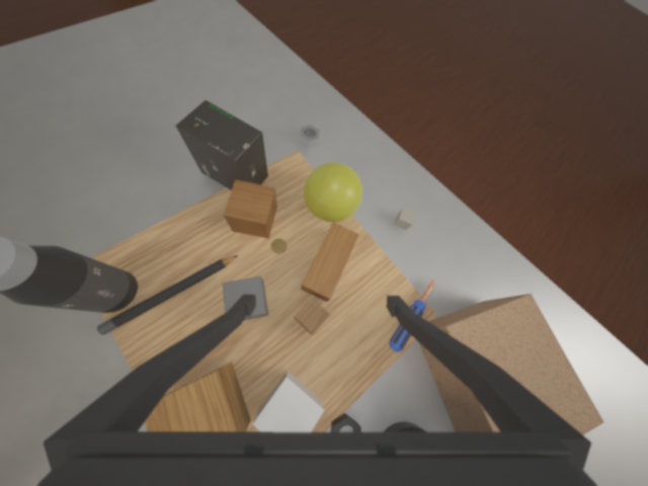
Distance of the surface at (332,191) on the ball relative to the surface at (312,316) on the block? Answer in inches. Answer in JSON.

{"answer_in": 4.9}

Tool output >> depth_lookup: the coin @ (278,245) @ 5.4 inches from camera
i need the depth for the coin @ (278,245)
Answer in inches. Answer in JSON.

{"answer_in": 5.4}

